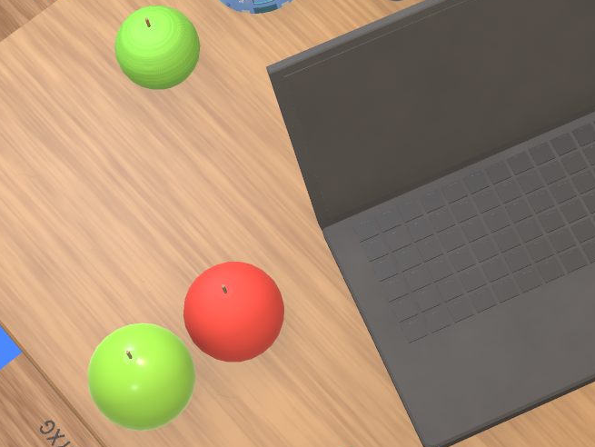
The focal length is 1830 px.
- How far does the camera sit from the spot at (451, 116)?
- 1.39 m.
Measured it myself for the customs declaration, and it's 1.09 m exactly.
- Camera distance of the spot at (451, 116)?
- 1.09 m.
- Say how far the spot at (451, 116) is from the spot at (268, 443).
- 0.22 m.
